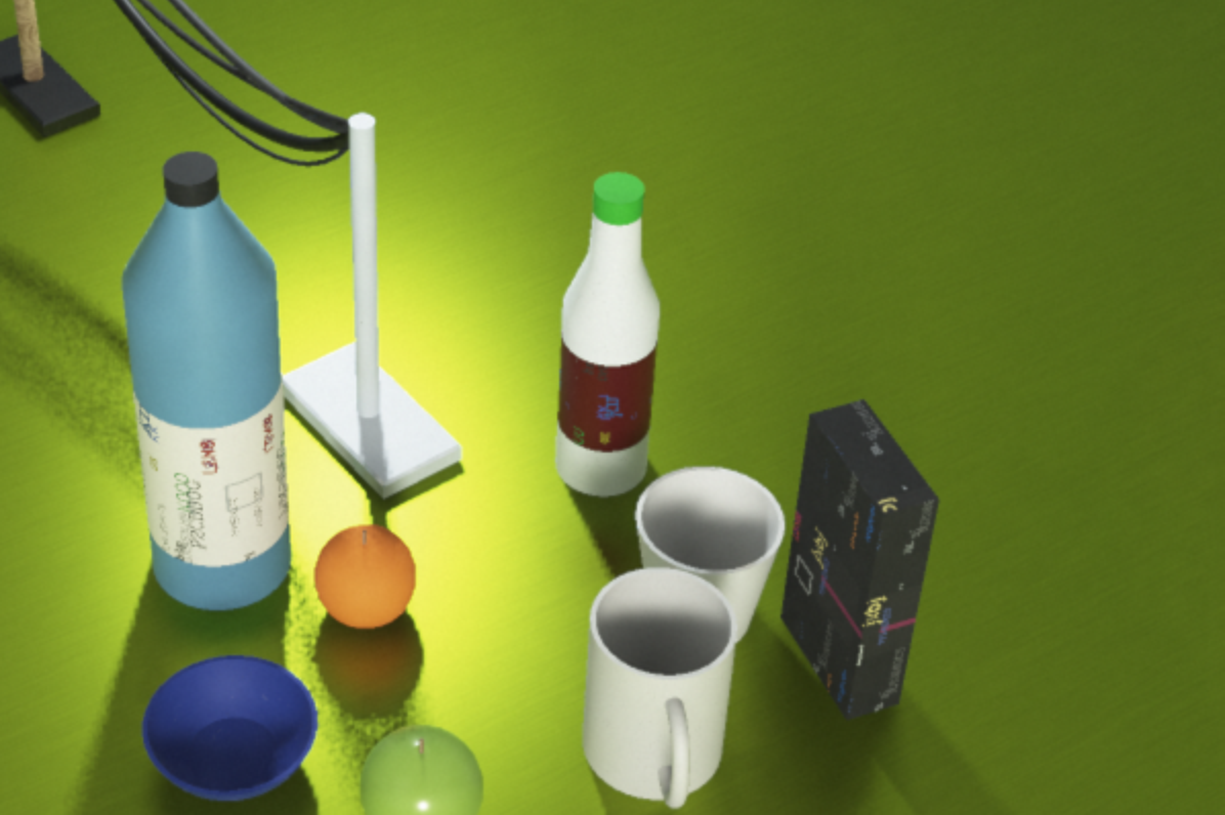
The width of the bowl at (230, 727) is 0.09 metres.
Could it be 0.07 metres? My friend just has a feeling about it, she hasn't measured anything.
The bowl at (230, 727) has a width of 0.09 metres.
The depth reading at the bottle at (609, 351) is 1.43 metres.
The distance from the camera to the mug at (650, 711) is 1.27 metres.
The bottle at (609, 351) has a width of 0.06 metres.
